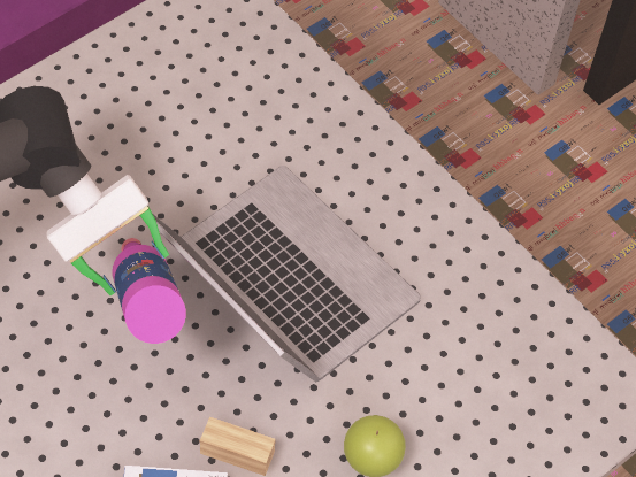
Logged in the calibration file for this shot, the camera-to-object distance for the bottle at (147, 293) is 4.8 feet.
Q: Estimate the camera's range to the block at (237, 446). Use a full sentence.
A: Relative to the camera, the block at (237, 446) sits at a depth of 5.3 feet.
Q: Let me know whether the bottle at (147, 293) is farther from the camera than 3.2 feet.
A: yep
